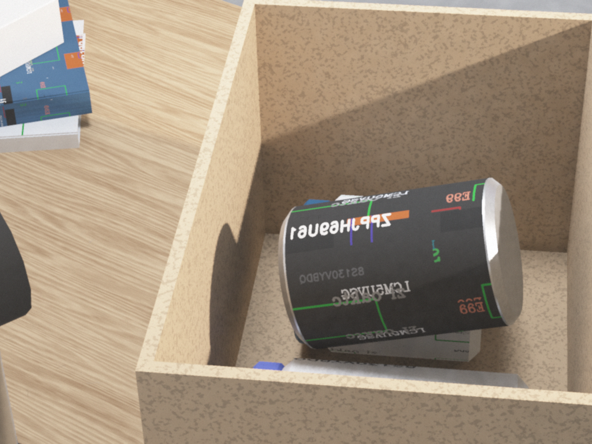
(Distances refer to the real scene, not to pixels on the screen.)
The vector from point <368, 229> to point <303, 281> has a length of 0.04 metres.
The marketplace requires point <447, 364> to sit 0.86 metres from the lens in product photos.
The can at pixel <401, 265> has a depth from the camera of 0.77 metres.
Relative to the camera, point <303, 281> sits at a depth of 0.78 metres.
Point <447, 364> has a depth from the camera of 0.9 metres.
